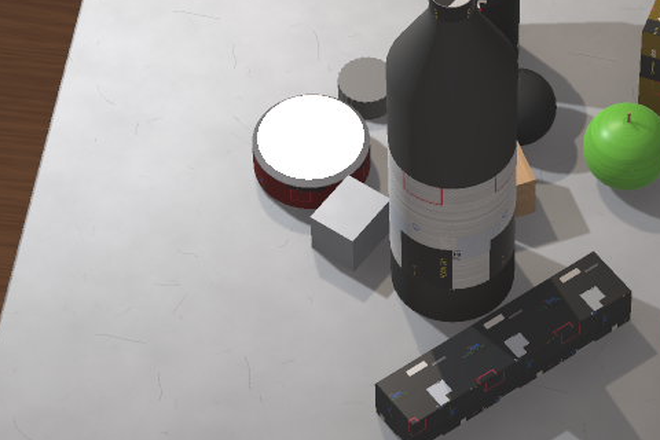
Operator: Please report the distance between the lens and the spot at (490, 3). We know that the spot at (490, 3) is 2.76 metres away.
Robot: 2.76 metres, as you mentioned.
